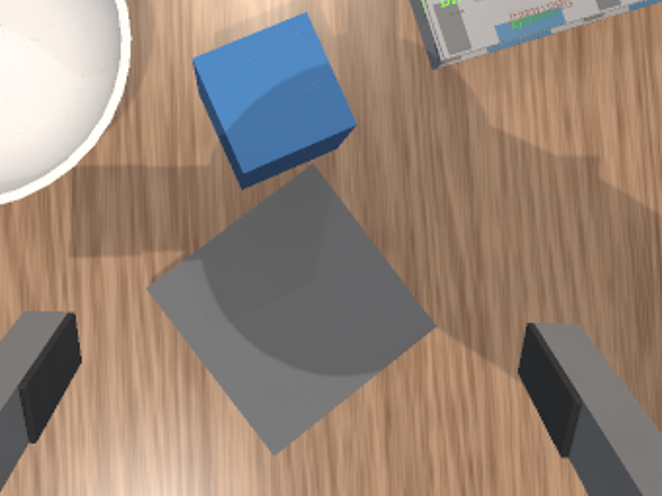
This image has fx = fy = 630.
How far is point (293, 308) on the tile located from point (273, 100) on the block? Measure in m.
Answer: 0.073
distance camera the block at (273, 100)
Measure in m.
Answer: 0.192
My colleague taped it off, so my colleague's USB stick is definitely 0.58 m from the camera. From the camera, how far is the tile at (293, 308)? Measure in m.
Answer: 0.222
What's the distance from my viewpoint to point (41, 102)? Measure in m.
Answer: 0.214
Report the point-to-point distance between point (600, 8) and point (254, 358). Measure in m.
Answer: 0.18
